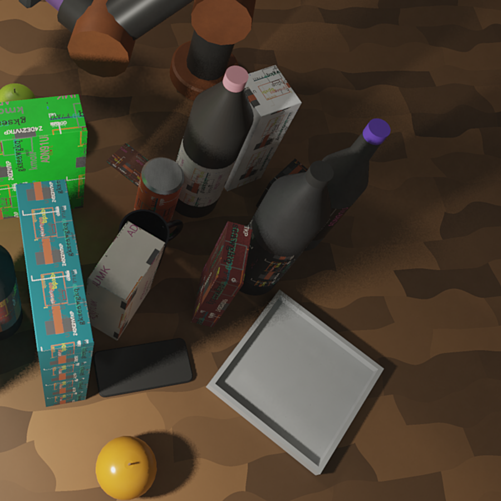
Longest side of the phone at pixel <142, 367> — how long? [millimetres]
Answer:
Around 142 millimeters, longest side.
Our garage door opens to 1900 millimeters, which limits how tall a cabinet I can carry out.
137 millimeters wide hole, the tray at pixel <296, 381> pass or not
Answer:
No
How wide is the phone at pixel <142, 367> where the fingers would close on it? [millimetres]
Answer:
68 millimeters wide.
